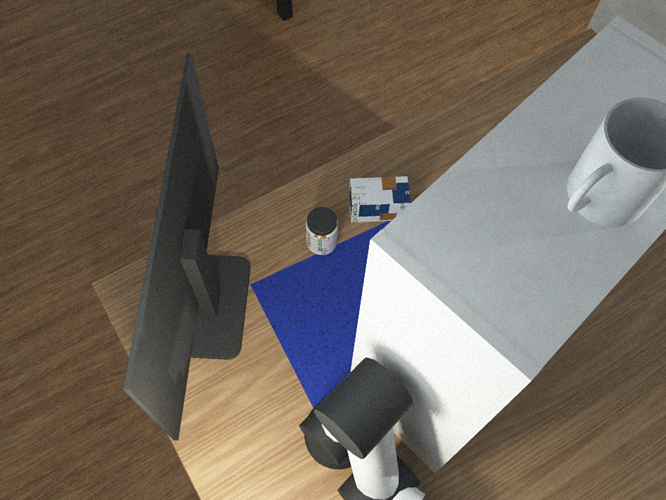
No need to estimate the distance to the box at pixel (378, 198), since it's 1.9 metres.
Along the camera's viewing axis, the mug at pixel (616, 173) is 0.922 metres out.
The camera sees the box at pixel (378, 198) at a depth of 1.9 metres.
